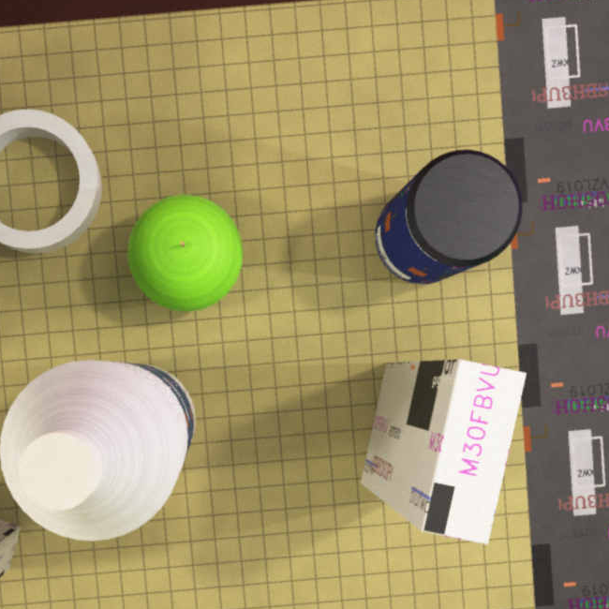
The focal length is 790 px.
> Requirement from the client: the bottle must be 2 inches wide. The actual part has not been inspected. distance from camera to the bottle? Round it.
13 inches.
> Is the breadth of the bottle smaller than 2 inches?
no
